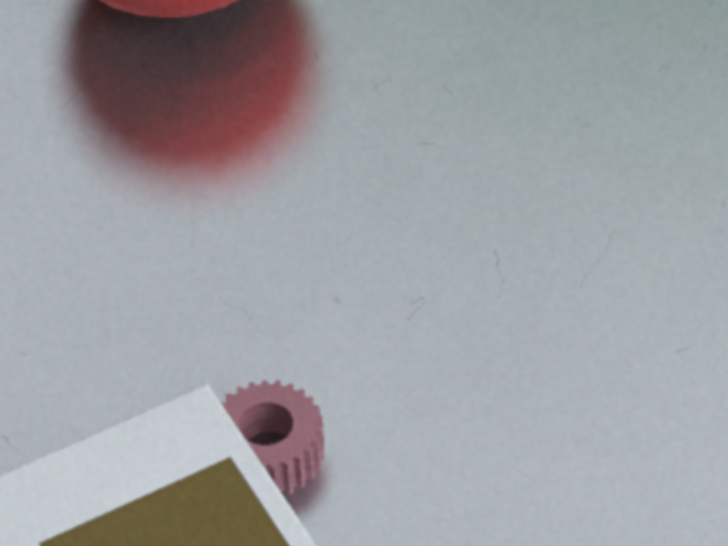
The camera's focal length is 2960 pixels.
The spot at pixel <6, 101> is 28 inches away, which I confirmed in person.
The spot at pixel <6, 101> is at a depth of 28 inches.
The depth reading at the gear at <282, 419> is 25.1 inches.
